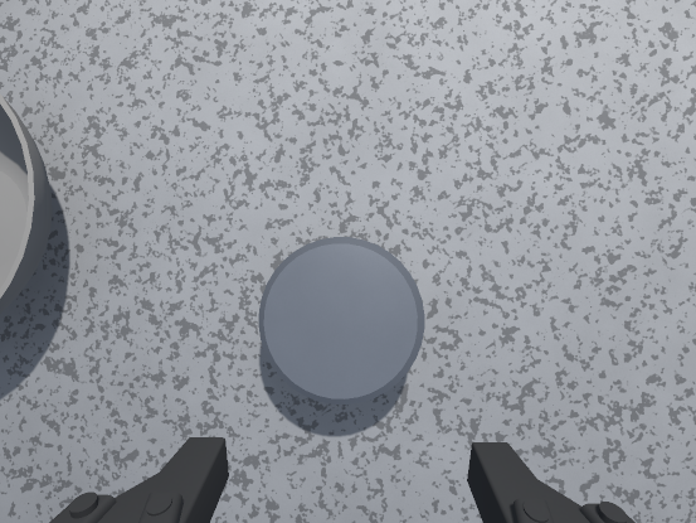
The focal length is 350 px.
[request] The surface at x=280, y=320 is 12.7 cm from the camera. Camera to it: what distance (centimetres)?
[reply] 12.7 cm
